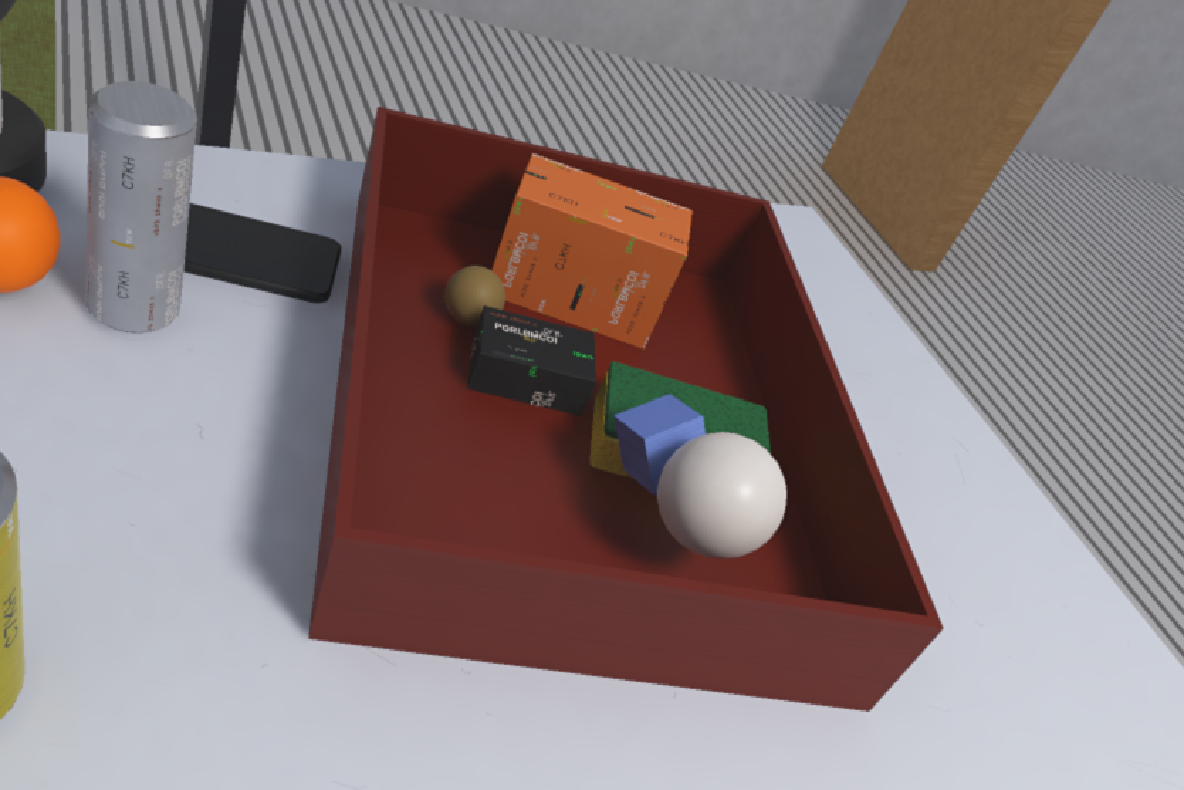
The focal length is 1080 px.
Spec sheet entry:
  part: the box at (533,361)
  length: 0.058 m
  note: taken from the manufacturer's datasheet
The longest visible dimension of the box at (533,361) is 0.058 m.
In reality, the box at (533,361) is 0.041 m wide.
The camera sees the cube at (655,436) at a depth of 0.432 m.
